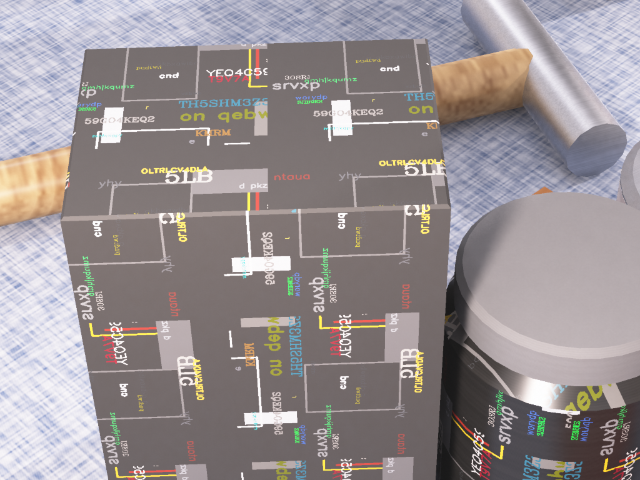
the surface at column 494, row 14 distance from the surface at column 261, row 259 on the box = 12.3 inches.
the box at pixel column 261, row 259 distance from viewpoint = 14.6 inches.
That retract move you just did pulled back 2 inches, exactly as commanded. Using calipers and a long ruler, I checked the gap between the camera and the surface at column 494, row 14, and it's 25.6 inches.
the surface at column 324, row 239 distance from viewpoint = 14.4 inches.
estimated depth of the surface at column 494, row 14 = 25.6 inches.
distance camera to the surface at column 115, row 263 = 14.5 inches.
